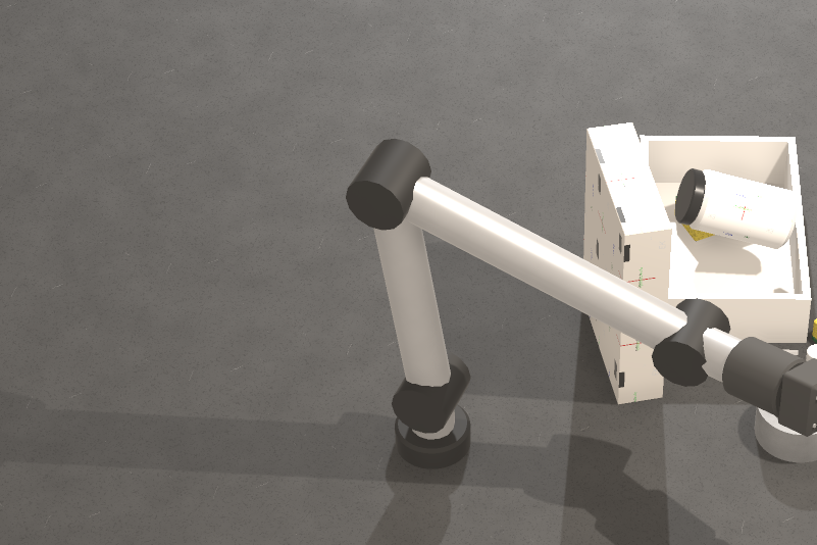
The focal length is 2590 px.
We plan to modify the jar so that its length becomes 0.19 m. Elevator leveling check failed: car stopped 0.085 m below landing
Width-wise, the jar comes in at 0.07 m.
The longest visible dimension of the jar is 0.15 m.
